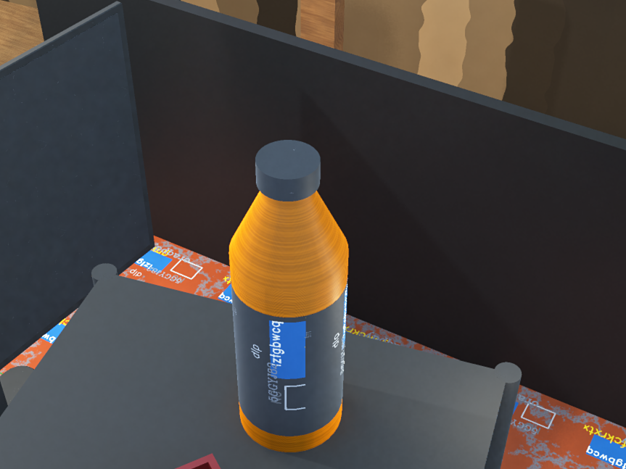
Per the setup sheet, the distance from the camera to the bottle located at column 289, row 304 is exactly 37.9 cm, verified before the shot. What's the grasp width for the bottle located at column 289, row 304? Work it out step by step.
Distance from the camera = 37.9 cm (as stated)
Endpoints: (231, 296), (346, 296)
Apparent size = 346 − 231 = 115 px
Focal length ≈ 1000 px
Actual size = distance from the camera × apparent size / focal length = 37.9 × 115 / 1000 = 4.4 cm
